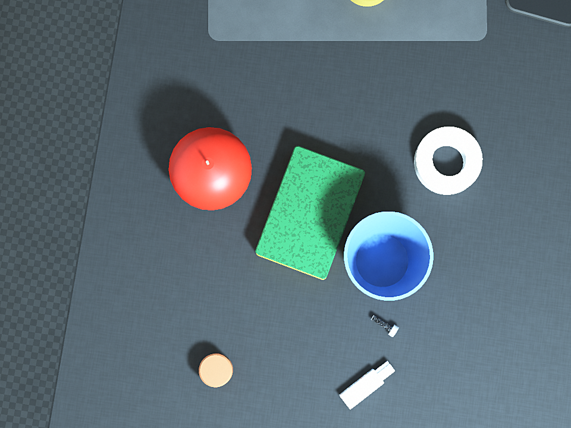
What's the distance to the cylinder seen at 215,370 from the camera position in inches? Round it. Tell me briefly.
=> The cylinder seen at 215,370 is at a depth of 44 in.
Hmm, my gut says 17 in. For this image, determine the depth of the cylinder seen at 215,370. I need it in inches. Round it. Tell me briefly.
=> In camera coordinates, the cylinder seen at 215,370 has a depth of 44 in.
